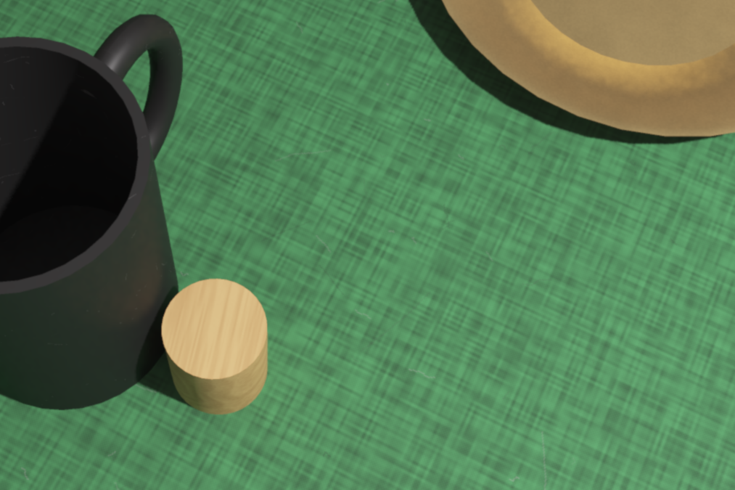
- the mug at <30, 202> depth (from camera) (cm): 38
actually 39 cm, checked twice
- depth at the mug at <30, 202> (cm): 39
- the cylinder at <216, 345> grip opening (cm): 3
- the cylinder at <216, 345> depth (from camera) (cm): 34
